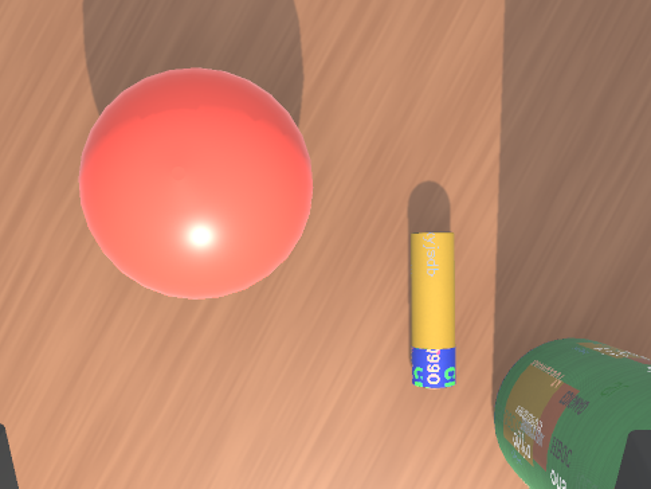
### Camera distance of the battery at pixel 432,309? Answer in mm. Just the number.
243

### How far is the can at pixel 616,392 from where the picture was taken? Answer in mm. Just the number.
179

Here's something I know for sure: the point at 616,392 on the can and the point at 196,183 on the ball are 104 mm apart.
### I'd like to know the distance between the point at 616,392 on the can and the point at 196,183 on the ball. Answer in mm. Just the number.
104

